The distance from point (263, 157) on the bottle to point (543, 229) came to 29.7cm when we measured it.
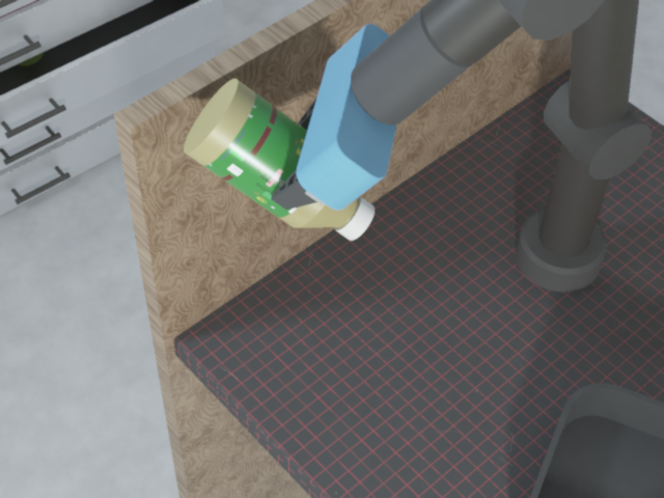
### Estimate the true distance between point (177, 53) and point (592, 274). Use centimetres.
Around 96.6cm

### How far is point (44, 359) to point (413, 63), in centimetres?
Around 112.6cm

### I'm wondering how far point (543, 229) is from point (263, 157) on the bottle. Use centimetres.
29.7cm

